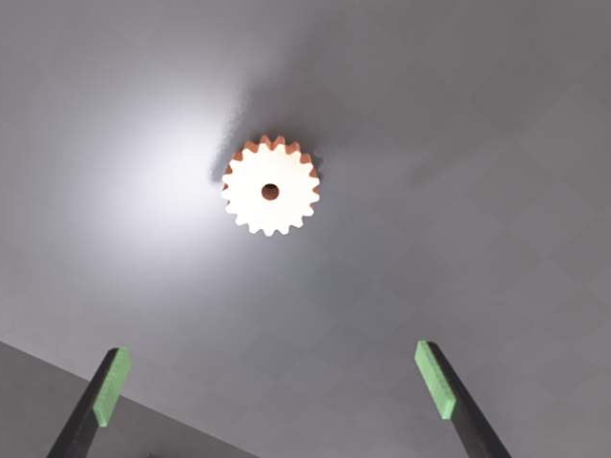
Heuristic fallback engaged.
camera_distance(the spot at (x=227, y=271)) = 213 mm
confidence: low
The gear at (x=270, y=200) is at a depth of 176 mm.
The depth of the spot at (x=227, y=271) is 211 mm.
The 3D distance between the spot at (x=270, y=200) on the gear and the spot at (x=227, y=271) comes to 59 mm.
